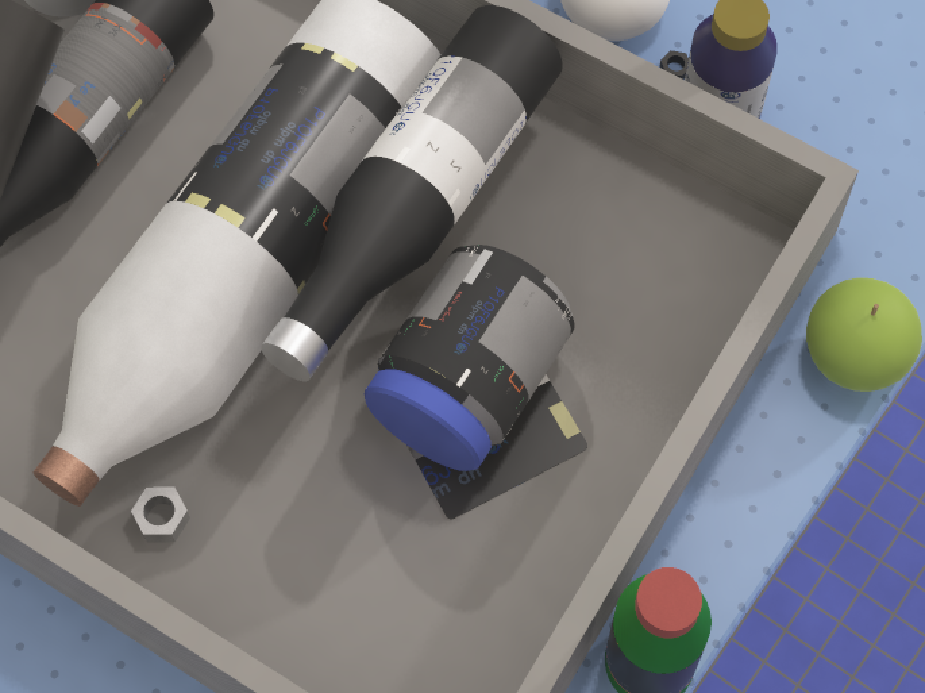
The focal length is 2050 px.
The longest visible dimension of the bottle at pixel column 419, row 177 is 23.6 cm.
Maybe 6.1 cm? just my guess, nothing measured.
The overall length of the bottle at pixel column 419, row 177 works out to 23.6 cm.
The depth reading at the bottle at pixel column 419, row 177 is 106.4 cm.
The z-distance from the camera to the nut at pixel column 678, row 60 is 121.2 cm.
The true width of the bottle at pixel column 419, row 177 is 5.9 cm.
